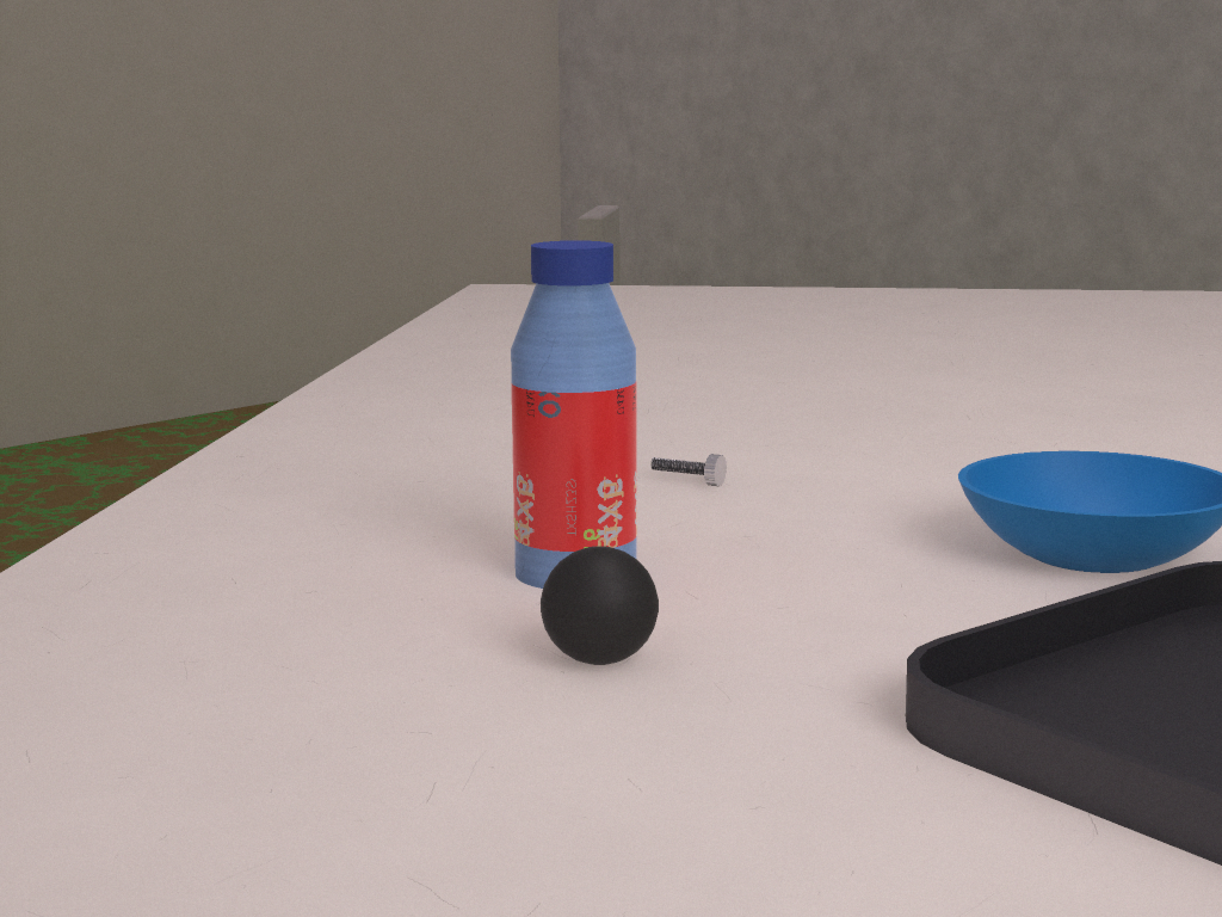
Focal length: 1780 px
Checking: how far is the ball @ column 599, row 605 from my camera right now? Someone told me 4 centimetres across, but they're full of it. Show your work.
Physical size ≈ 3.7 cm
Edge pixels: (558, 646), (640, 564)
Size in the image = √((640 − 558)² + (646 − 564)²) = 116 px
Depth = focal length × physical size ÷ size in the image = 1780 × 3.7 ÷ 116 = 56.8 cm
